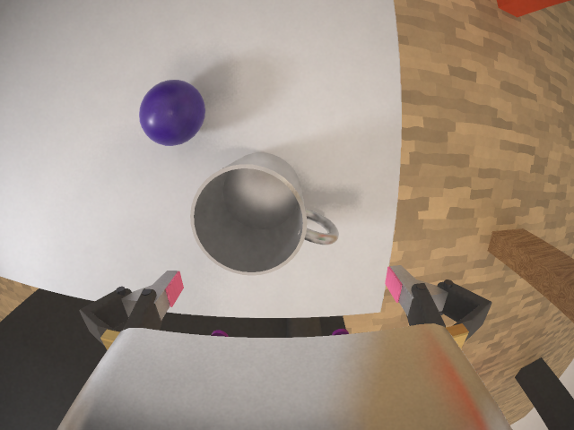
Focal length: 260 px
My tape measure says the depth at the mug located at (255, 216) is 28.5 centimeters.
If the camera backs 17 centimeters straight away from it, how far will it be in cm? 45.5 centimeters
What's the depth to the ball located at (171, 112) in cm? 19.3 centimeters
